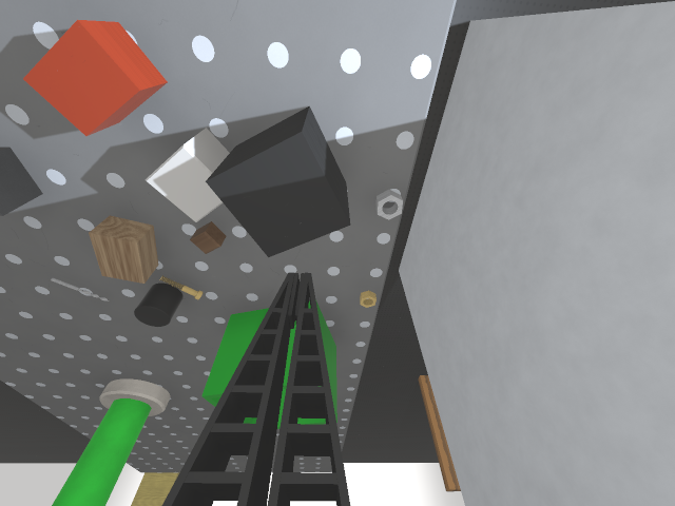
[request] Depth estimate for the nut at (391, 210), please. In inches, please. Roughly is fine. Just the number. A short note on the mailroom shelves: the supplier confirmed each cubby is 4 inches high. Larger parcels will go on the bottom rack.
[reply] 9
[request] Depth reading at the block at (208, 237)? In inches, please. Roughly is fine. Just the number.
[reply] 9
